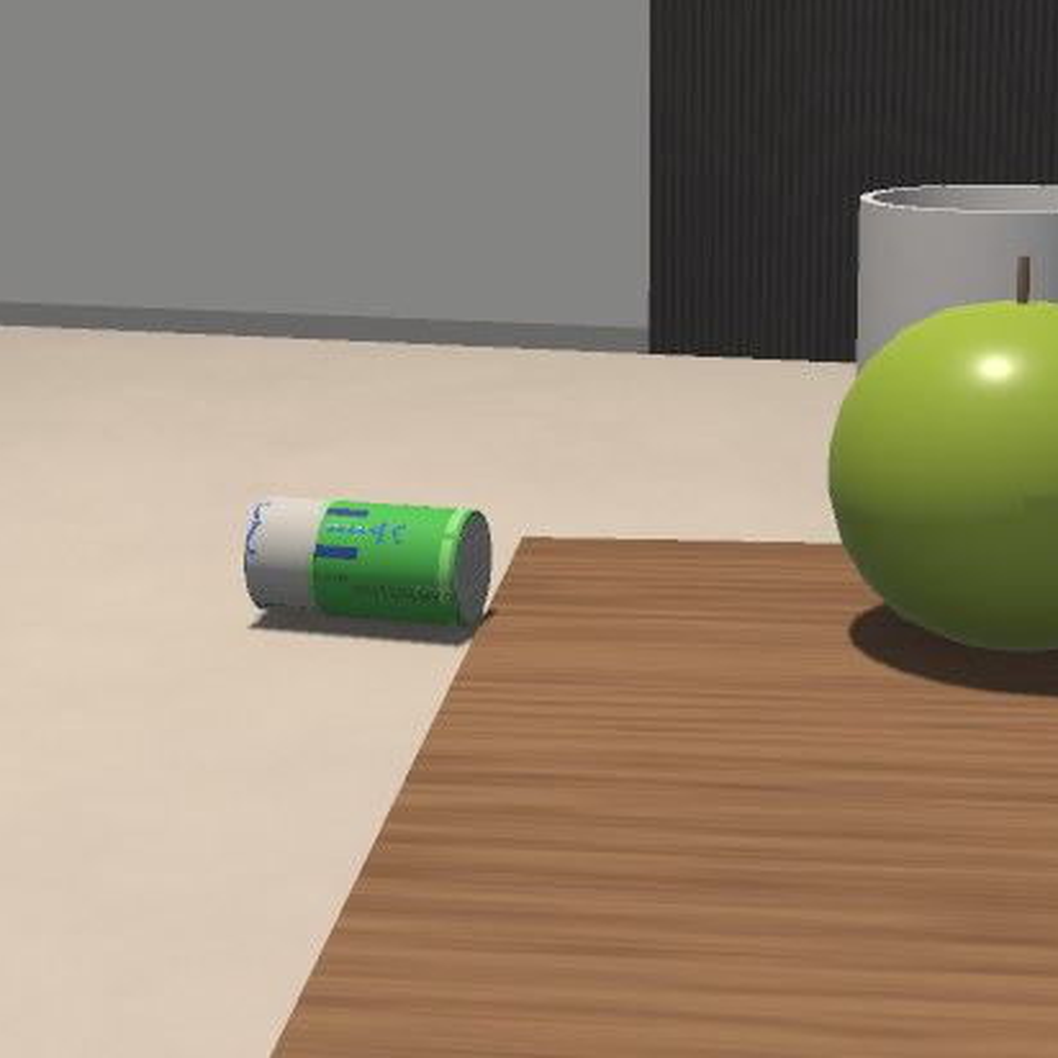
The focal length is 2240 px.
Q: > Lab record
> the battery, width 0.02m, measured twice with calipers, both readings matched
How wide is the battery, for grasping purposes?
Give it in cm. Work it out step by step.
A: True size = 2.0 cm, as given
There's nothing to calculate: the width is 2.0 cm.
